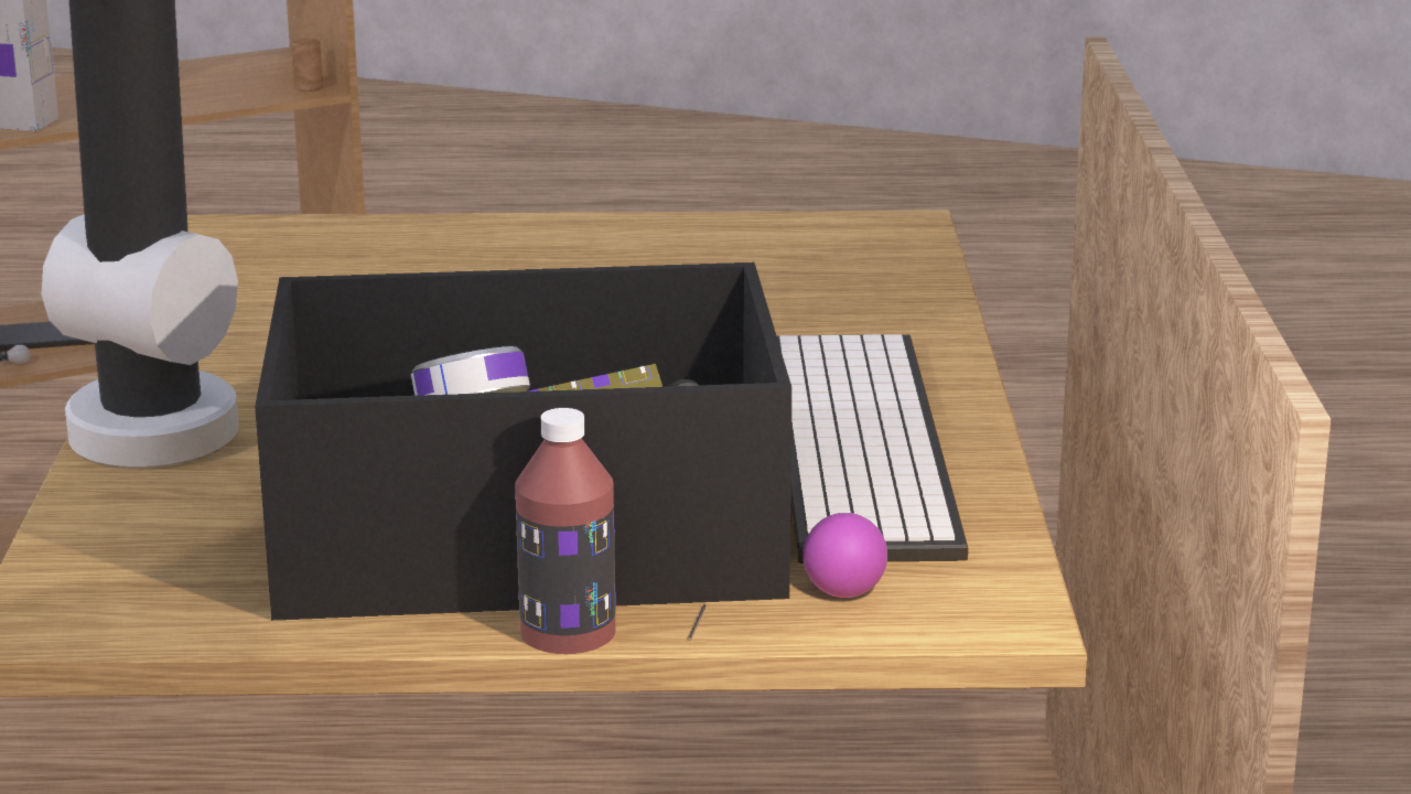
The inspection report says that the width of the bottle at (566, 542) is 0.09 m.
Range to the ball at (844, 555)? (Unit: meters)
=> 2.5 m
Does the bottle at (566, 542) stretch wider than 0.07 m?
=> yes
